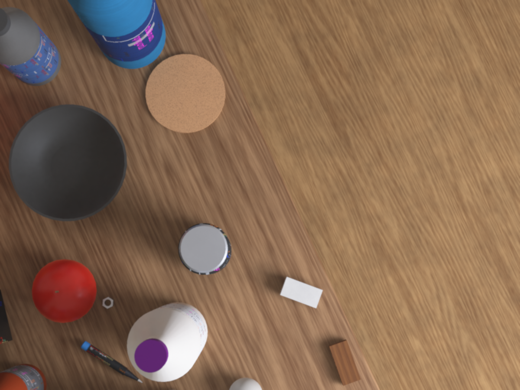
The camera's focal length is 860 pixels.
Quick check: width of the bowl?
Approximately 14.5 centimeters.
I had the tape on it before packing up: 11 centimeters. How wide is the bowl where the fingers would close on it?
11 centimeters.
